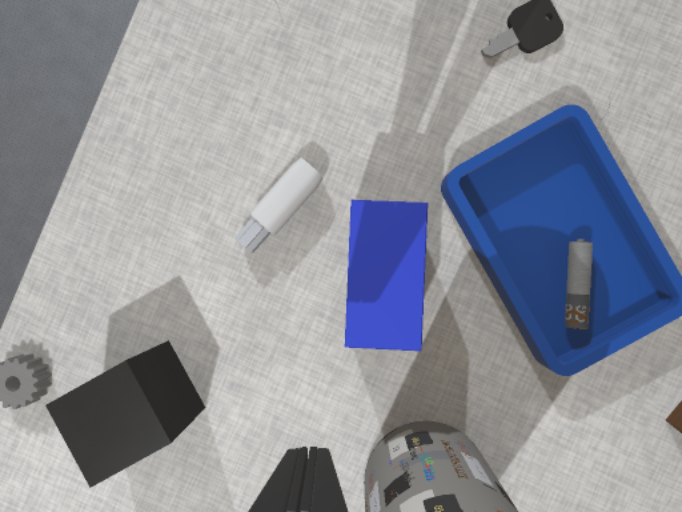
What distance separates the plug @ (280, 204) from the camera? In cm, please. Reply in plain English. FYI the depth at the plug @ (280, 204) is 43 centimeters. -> It's 43 centimeters.
